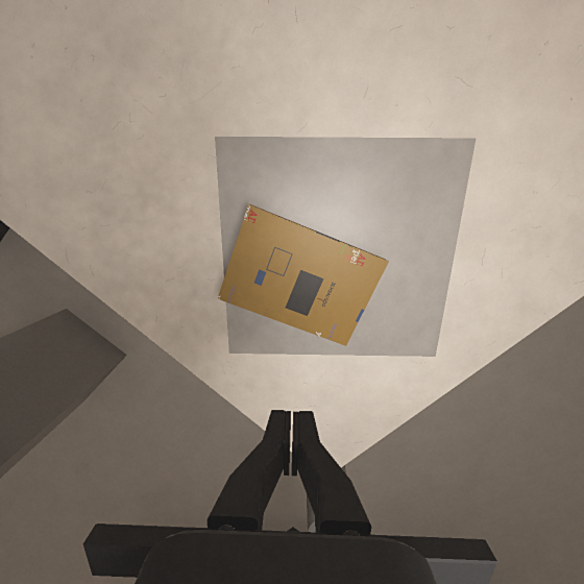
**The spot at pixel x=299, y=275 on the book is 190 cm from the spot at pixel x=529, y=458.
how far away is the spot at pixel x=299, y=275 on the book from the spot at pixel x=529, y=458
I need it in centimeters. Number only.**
190

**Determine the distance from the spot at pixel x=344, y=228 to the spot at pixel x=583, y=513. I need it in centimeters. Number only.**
241.6

